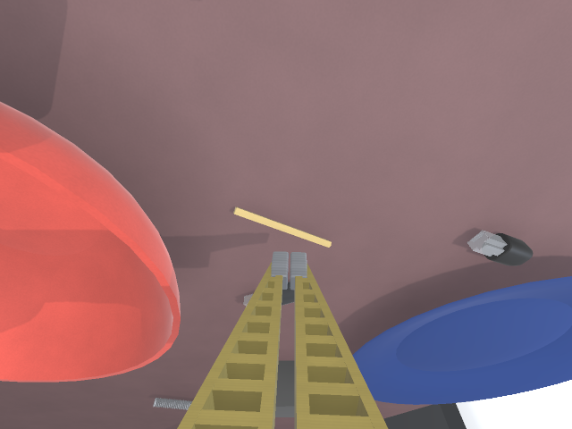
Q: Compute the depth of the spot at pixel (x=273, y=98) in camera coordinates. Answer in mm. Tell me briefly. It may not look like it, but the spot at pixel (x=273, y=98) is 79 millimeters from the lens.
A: 79 millimeters.
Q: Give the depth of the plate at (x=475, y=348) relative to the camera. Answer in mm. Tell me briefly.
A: The depth is 198 millimeters.
